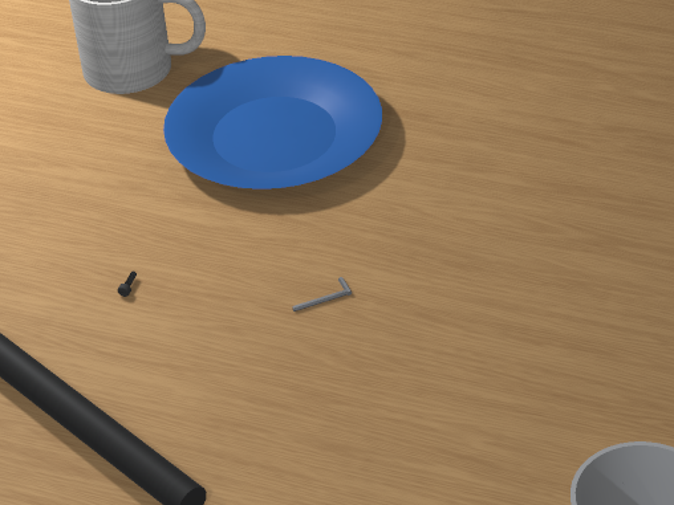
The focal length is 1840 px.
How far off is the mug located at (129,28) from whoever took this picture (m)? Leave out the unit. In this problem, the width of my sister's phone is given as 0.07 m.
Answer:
1.53
